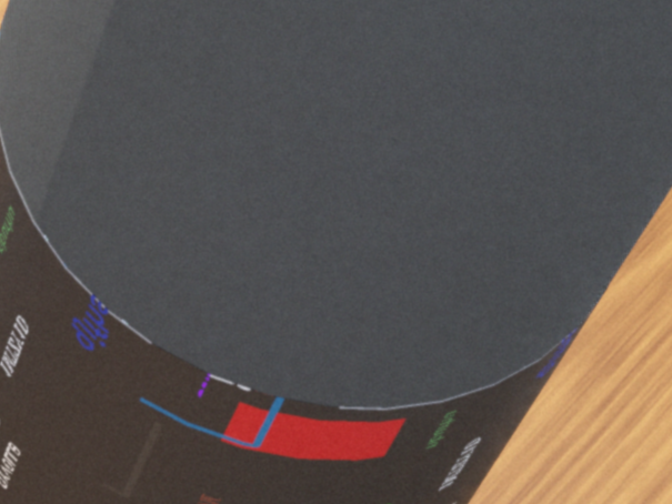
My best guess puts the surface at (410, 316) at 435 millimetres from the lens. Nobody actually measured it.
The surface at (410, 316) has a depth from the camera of 416 millimetres.
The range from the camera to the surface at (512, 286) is 415 millimetres.
